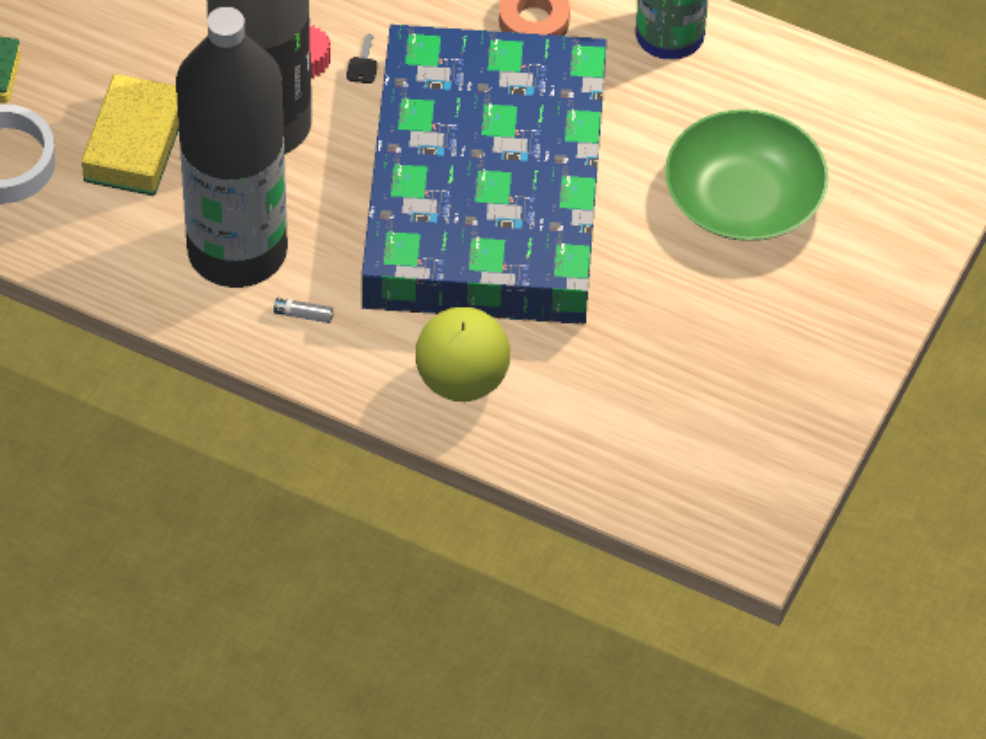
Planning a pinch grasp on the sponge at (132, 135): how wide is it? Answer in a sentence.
For the sponge at (132, 135), the width is 0.2 feet.
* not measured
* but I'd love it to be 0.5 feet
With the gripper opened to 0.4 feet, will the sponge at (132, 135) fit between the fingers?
Yep.
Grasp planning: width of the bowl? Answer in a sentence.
The physical width of the bowl comes out to 0.5 feet.
